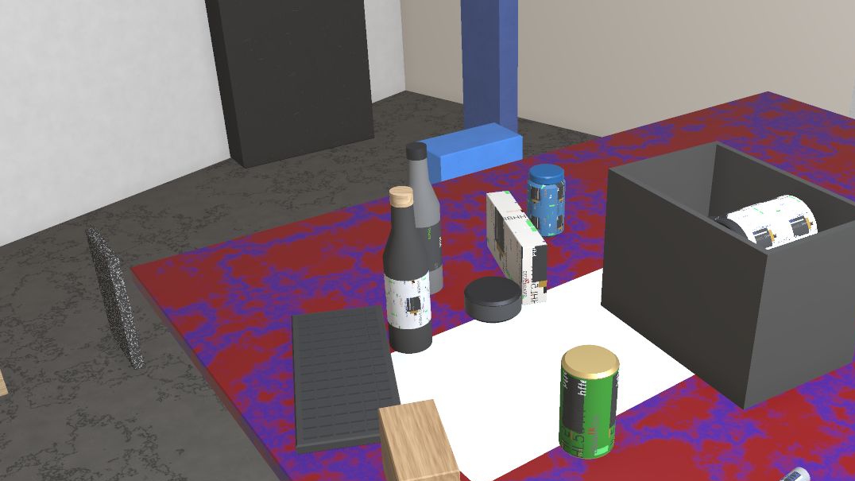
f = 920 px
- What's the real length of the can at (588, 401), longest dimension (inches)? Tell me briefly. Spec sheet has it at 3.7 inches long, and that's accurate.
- The answer is 3.7 inches.
